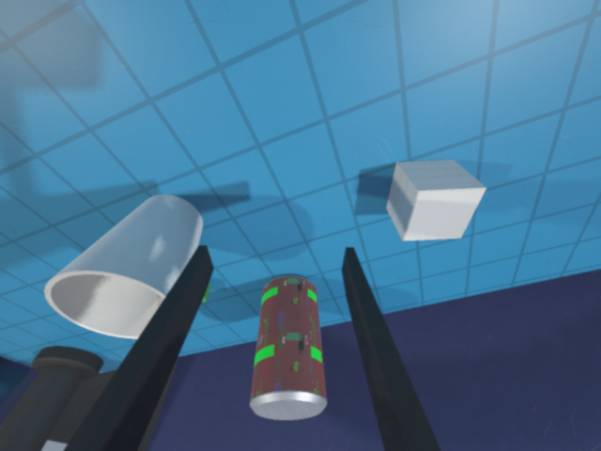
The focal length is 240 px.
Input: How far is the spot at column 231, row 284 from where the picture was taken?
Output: 292 millimeters
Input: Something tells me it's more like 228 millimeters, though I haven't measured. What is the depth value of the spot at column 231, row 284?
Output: 292 millimeters
